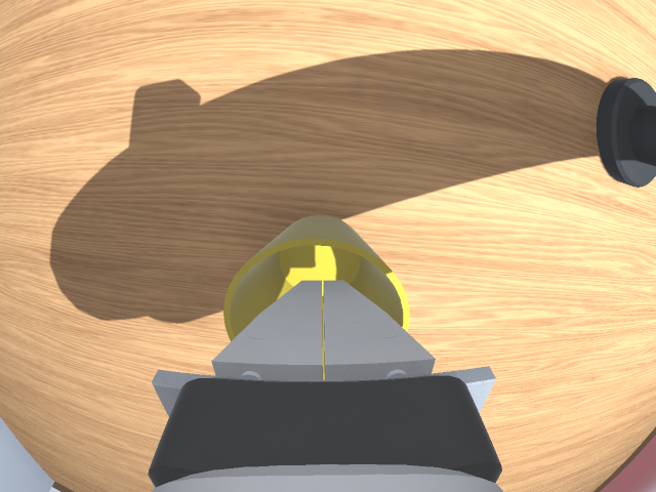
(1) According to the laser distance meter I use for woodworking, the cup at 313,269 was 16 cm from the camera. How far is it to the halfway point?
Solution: 8 cm.
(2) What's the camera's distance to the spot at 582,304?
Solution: Approximately 17.5 cm.
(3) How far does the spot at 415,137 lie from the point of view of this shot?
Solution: Approximately 13.9 cm.
